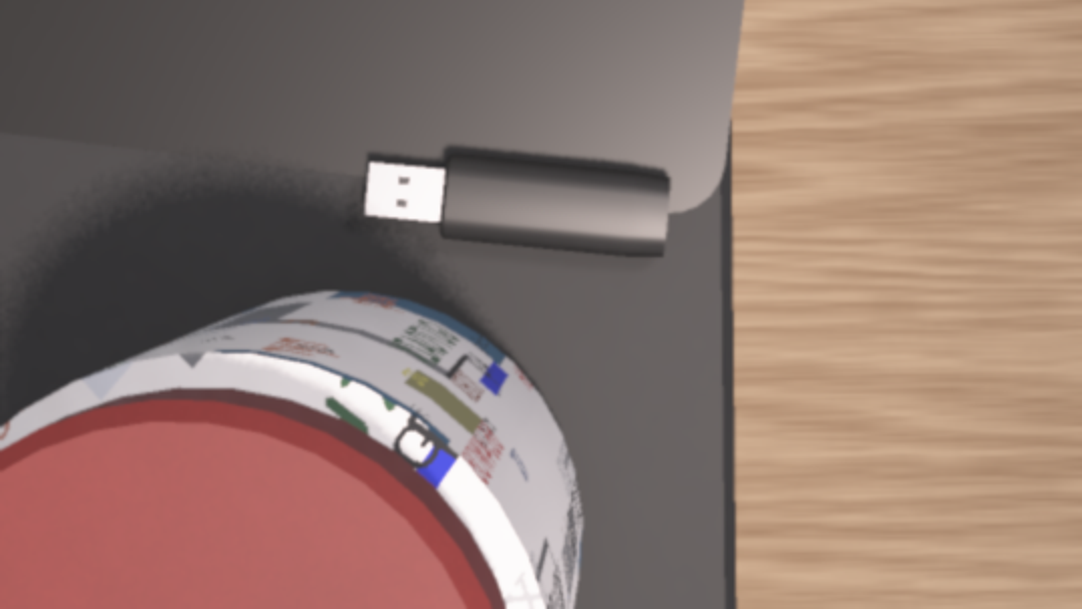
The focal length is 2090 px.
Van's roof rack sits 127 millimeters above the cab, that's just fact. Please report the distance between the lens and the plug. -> I'd estimate 322 millimeters.
